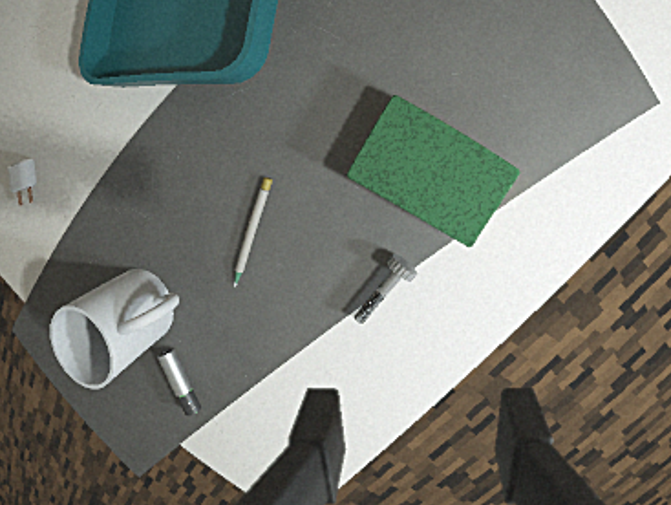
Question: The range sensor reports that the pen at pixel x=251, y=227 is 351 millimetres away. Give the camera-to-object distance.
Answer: I'll go with the given 351 millimetres.

